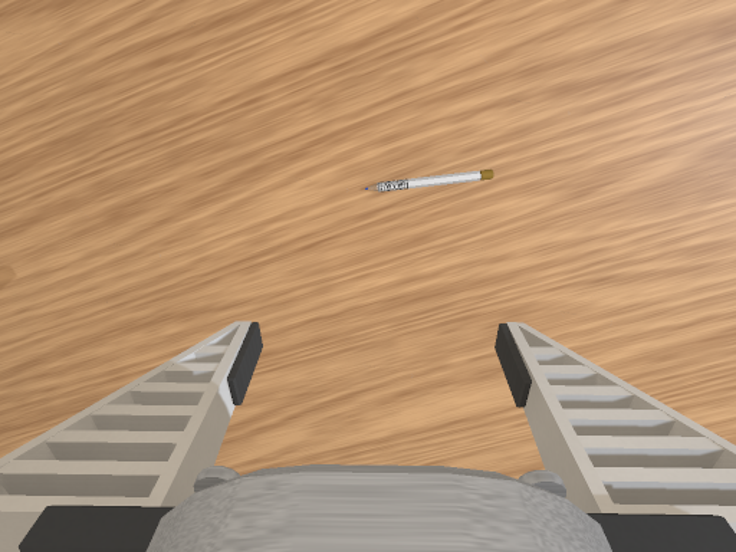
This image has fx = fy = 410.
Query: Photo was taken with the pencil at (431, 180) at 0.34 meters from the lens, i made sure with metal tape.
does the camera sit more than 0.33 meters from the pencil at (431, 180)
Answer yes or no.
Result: Yes
